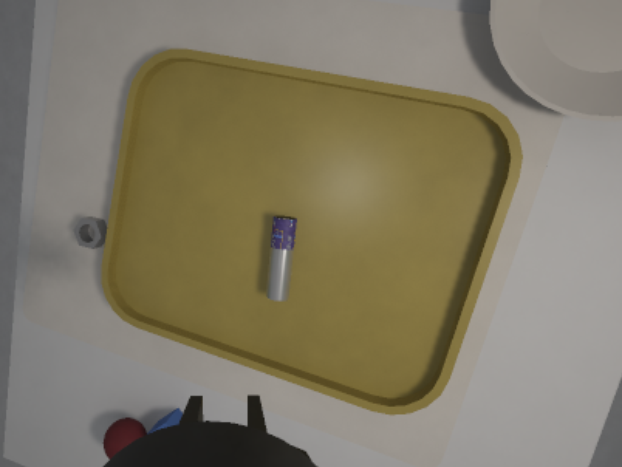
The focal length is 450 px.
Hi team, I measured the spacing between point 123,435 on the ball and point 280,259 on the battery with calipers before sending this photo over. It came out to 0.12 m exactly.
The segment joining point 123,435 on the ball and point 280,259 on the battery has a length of 0.12 m.
